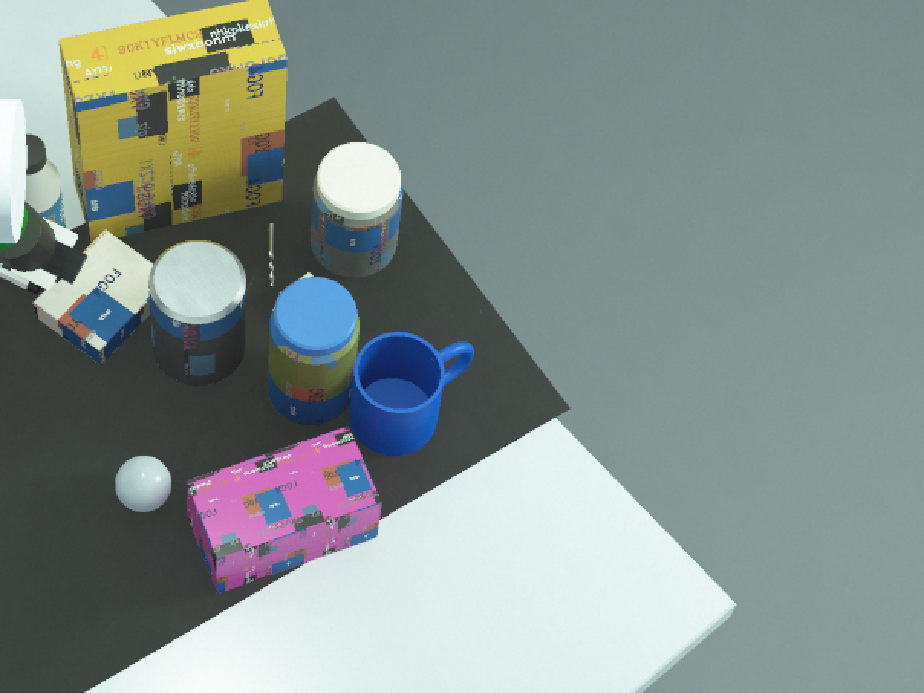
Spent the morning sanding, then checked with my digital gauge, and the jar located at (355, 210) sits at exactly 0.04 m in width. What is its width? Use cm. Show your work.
Real size = 4.0 cm, as given
There's nothing to calculate: the width is 4.0 cm.
